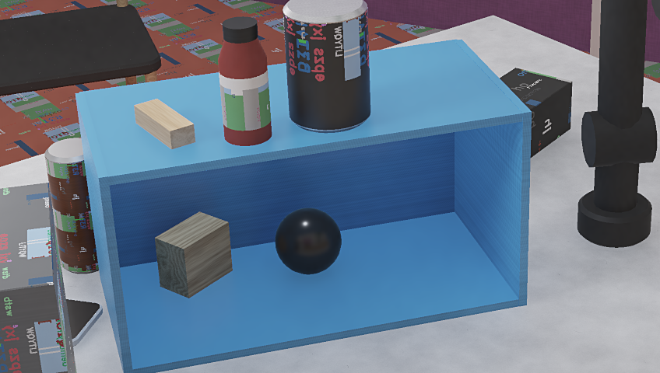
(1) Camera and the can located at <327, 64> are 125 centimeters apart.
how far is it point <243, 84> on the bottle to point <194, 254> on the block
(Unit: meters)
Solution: 0.24 metres
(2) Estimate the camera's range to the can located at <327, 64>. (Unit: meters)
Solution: 1.25 metres
